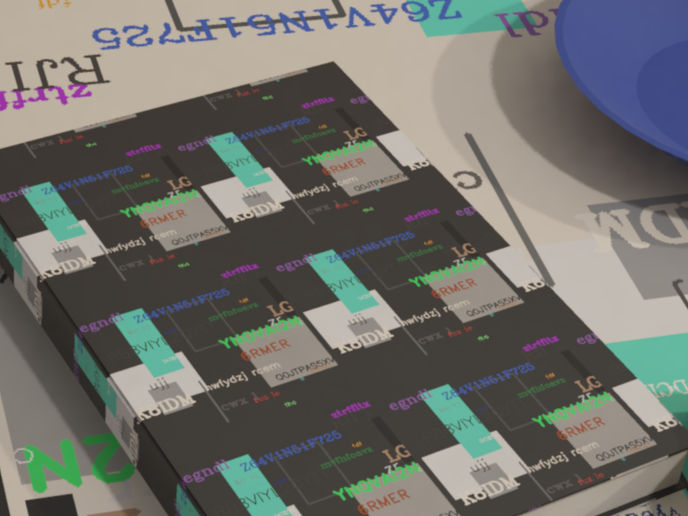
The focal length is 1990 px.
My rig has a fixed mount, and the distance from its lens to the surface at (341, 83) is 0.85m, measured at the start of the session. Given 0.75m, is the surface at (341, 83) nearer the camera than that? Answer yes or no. No
